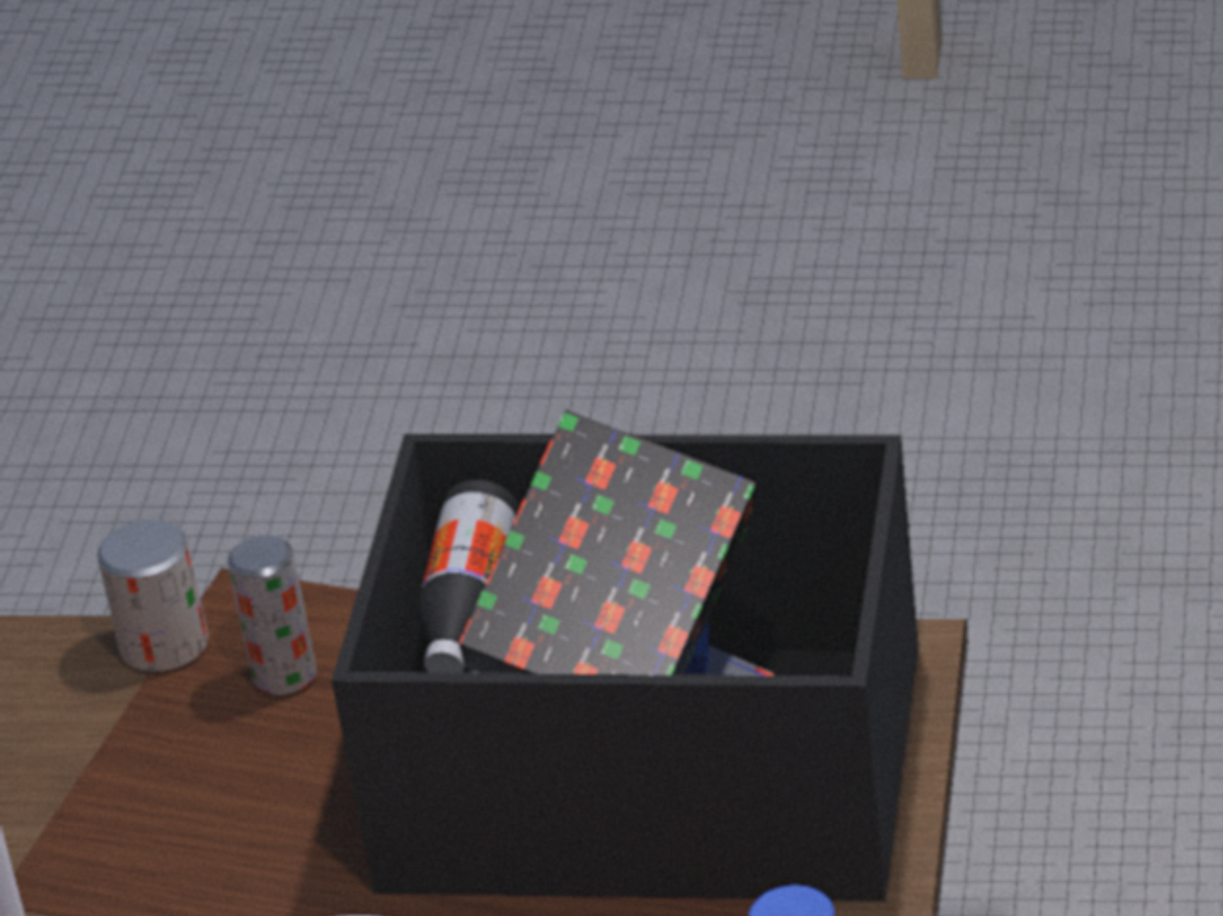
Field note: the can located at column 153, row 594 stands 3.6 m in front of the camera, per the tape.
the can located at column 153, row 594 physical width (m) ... 0.07
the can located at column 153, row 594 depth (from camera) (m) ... 3.6
